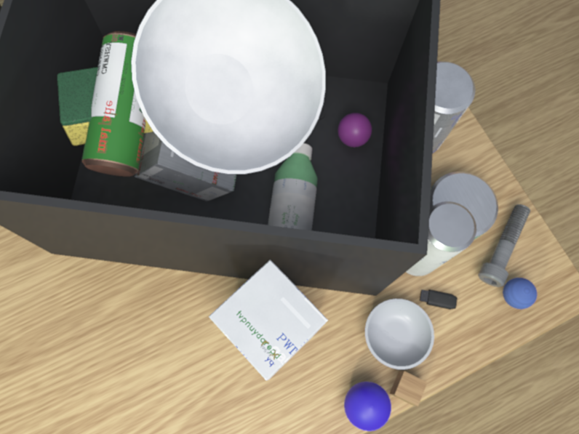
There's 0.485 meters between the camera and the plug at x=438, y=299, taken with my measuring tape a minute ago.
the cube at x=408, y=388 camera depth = 0.446 meters
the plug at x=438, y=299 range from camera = 0.485 meters
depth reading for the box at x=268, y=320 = 0.332 meters
